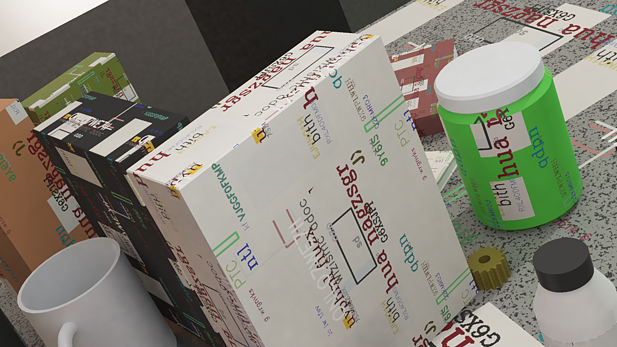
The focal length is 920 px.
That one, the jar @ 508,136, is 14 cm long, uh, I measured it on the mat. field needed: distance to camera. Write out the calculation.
Physical size = 14.0 cm, as given
Opposite edges: (479, 47), (539, 226)
Apparent size = √((539 - 479)² + (226 - 47)²) = 189 px
Distance from the camera = focal length × physical size / apparent size = 920 × 14.0 / 189 = 68.1 cm
